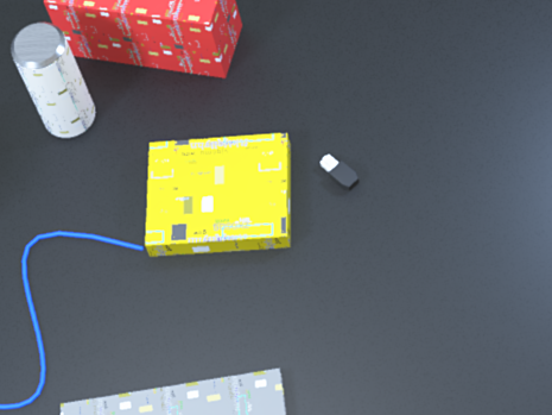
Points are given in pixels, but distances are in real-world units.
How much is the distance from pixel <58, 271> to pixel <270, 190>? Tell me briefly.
Straight line: 0.22 m.
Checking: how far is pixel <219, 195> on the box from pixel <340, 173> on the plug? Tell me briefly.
Roughly 0.12 m in a straight line.
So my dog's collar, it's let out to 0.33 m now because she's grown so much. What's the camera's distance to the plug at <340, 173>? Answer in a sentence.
That's 1.81 m.
